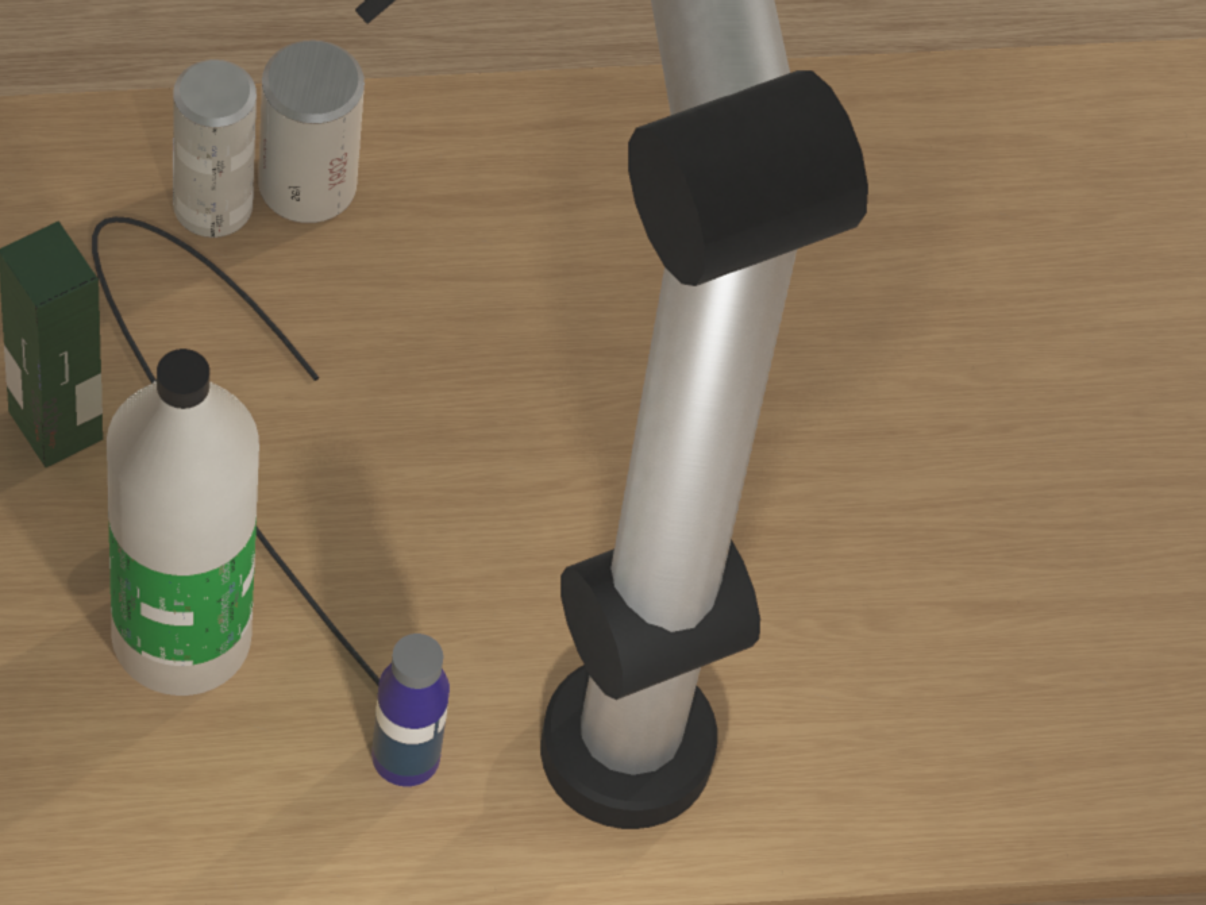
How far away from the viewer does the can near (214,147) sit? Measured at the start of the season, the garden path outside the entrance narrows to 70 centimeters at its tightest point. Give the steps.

Physical span ≈ 5.2 cm
Edge pixels: (173, 148), (254, 148)
Span in pixels = 254 − 173 = 81 px
Focal length ≈ 3900 px
Depth = focal length × physical span ÷ span in pixels = 3900 × 5.2 ÷ 81 = 250.4 cm
